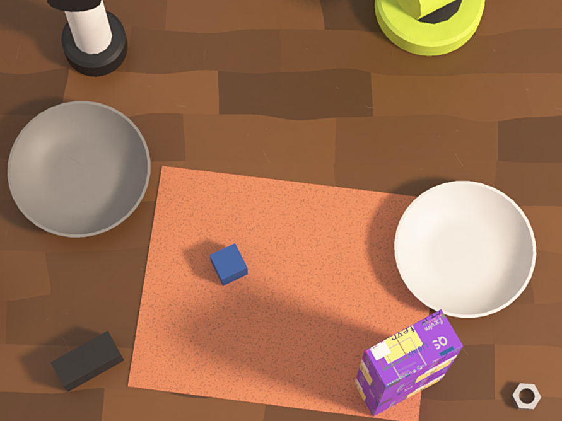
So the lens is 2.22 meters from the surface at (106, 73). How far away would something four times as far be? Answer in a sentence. That would be 8.88 meters.
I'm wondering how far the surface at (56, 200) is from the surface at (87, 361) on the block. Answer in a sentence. It comes to 0.26 meters.
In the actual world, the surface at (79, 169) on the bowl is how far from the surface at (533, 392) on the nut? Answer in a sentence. It comes to 0.73 meters.
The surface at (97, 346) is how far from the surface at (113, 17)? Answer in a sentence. I get 0.5 meters.
